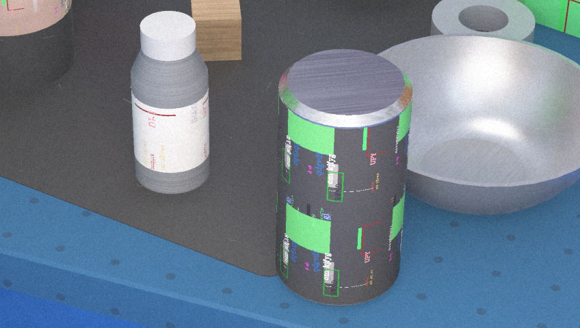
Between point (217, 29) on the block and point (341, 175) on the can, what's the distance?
Somewhere around 10 inches.
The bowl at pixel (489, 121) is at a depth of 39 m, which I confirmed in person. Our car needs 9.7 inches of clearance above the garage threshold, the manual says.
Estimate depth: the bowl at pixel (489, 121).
It looks closer to 39 inches, so I'd double-check that 39 m.
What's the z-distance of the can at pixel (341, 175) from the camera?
Depth: 32 inches.
